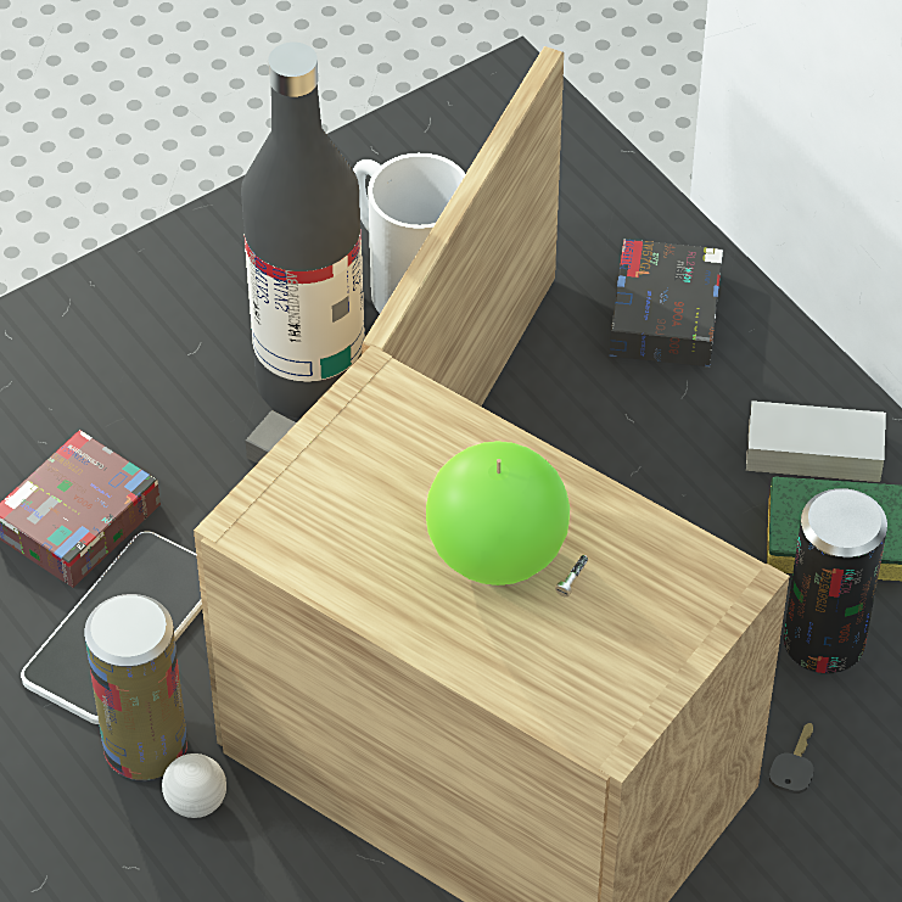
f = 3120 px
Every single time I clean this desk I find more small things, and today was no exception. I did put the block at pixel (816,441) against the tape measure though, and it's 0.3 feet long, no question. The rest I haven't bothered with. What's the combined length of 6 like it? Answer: 1.8 feet.
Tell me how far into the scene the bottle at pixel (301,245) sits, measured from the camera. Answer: About 6.6 feet.
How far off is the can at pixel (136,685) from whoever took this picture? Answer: About 6.2 feet.
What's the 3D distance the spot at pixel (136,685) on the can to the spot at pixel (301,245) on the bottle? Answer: About 1.1 feet.
